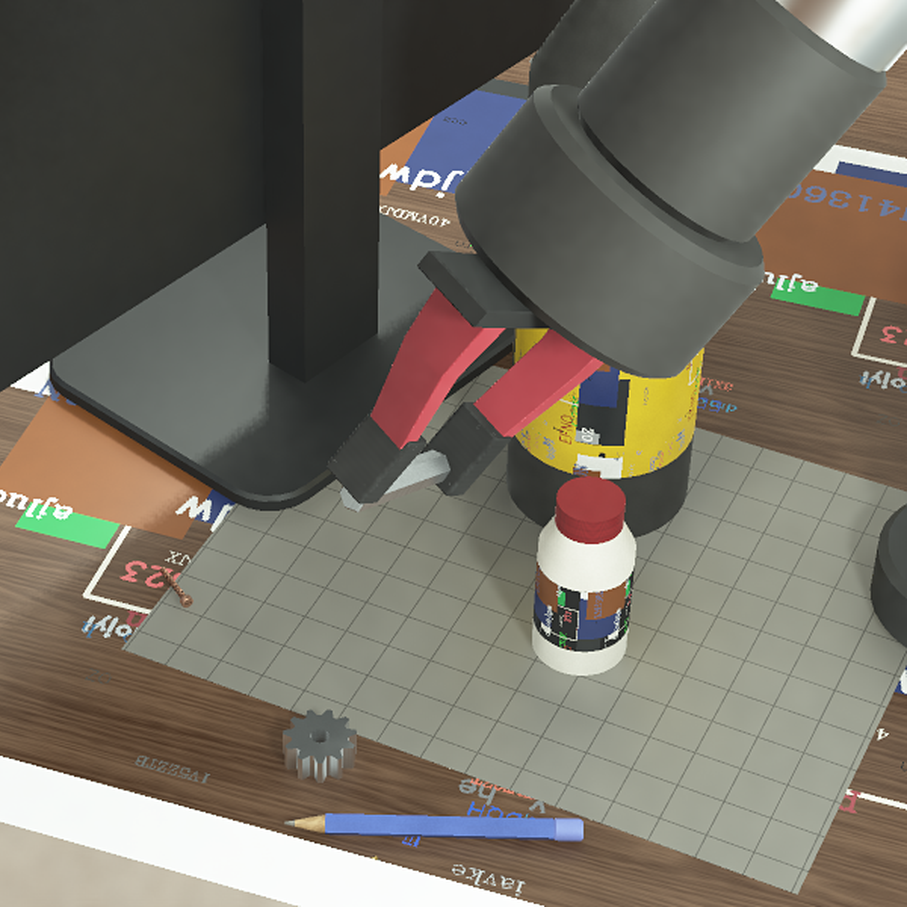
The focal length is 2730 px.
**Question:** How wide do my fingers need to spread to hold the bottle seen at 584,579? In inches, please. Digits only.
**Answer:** 1.6

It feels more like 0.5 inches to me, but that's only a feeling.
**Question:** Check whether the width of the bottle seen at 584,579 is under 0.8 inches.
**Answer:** No.

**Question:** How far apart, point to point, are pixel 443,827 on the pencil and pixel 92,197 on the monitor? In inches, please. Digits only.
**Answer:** 12.6

